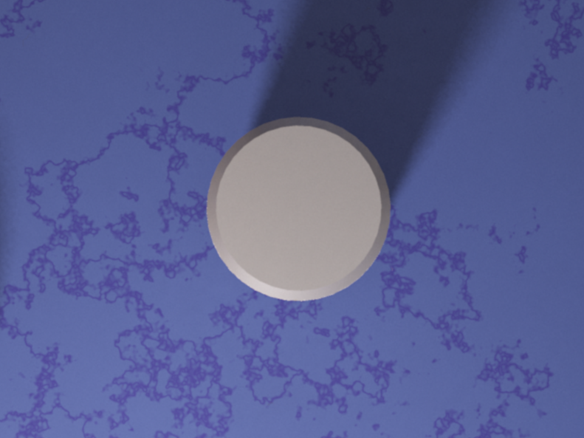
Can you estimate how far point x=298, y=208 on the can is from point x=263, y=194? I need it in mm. 15mm
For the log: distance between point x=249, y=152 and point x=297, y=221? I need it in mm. 33mm
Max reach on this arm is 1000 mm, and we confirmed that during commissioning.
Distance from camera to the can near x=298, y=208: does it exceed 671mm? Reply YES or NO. NO
